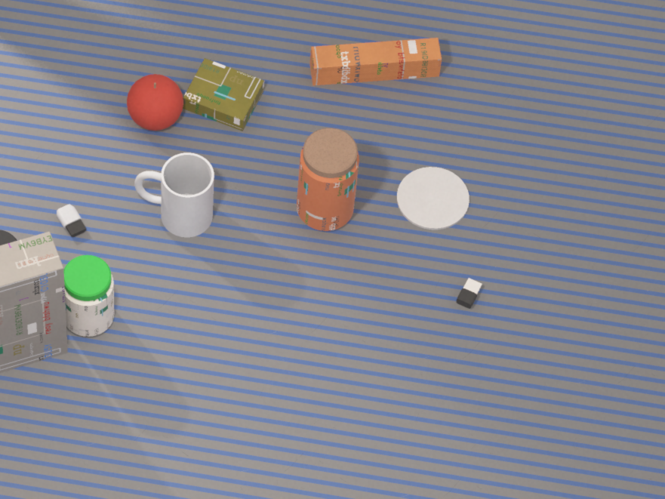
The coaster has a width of 0.1 m.
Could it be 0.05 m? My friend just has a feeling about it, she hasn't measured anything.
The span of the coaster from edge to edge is 0.1 m.
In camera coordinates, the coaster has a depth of 3.92 m.
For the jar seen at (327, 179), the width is 0.08 m.
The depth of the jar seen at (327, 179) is 3.79 m.
